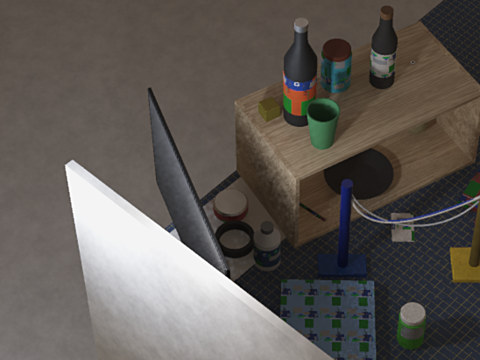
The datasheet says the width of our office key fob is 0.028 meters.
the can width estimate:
0.08 meters
